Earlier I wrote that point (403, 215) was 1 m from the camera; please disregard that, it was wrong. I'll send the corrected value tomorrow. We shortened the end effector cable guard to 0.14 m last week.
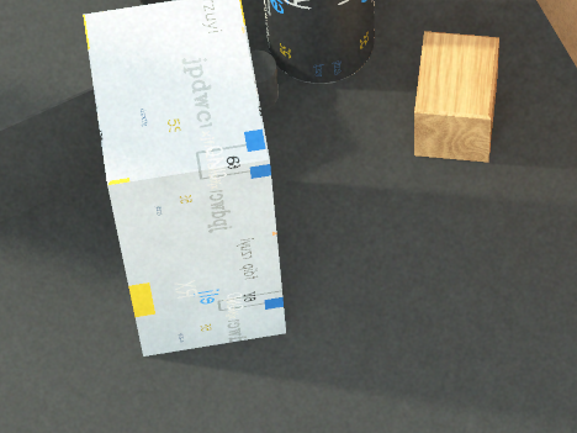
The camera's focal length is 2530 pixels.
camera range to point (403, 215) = 1.21 m
